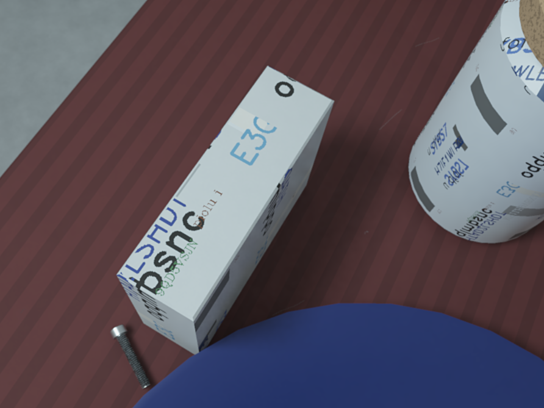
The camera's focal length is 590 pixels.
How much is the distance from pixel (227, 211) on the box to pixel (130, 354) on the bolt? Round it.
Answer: Straight-line distance, pixel (227, 211) on the box to pixel (130, 354) on the bolt: 3 inches.
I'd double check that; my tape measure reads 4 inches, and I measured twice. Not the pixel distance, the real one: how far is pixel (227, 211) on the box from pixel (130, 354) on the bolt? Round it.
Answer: The 3D distance between pixel (227, 211) on the box and pixel (130, 354) on the bolt comes to 4 inches.
